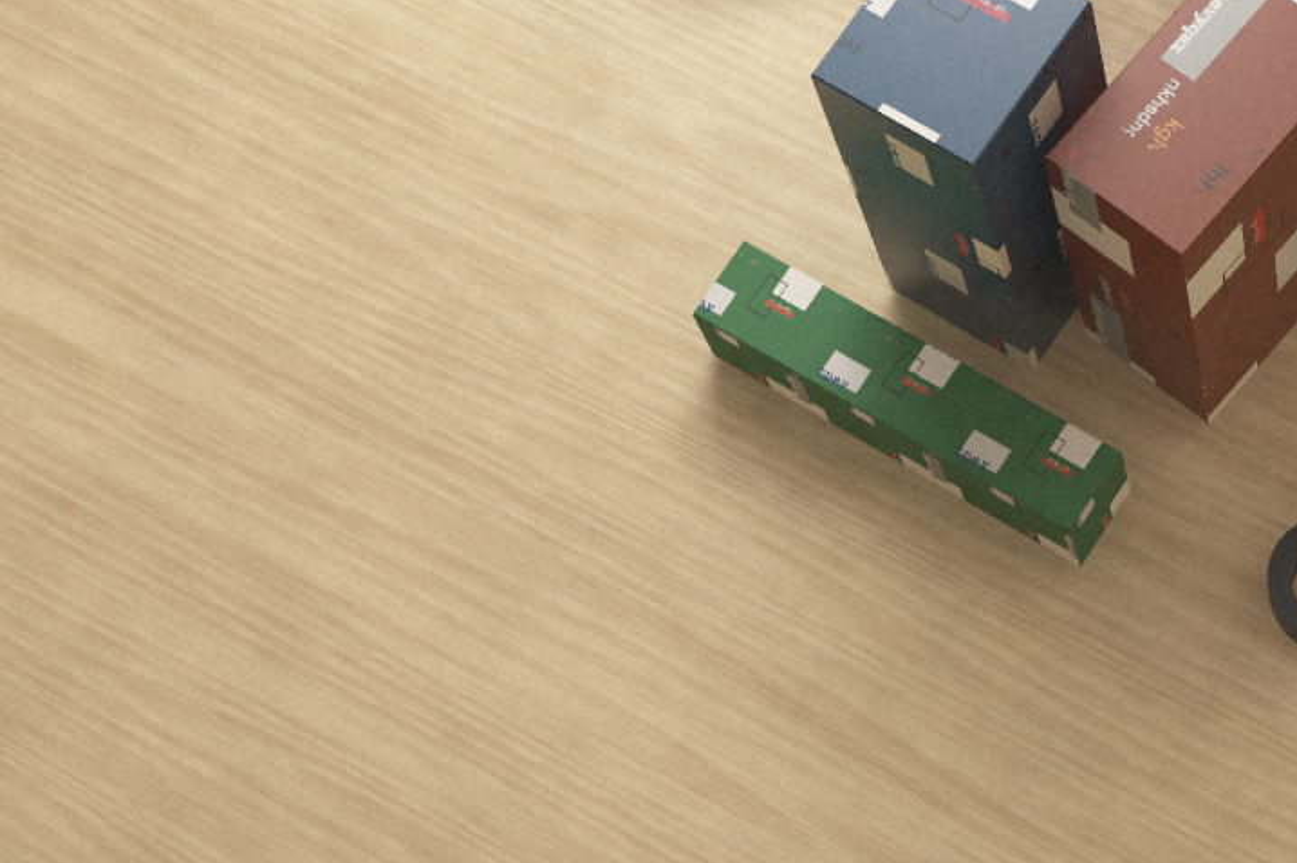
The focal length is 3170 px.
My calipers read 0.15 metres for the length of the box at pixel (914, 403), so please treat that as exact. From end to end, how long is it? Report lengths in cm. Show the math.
True size = 15.0 cm (given)
Answer: 15.0 cm
